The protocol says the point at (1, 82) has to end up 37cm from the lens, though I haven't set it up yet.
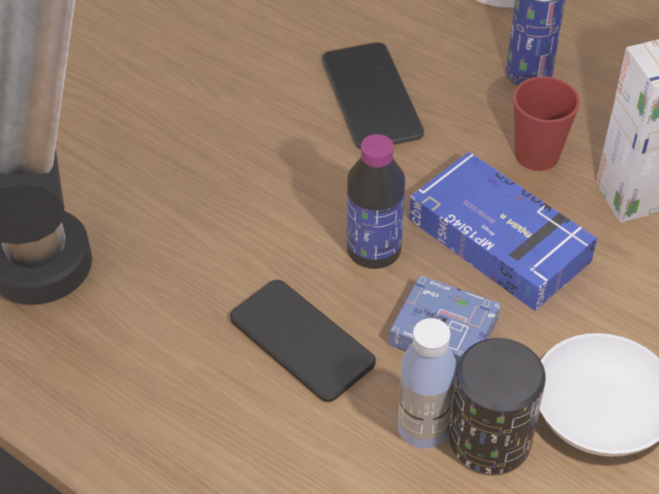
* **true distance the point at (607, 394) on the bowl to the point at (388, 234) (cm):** 26
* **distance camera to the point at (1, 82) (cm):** 107
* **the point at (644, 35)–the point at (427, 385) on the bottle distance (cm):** 63
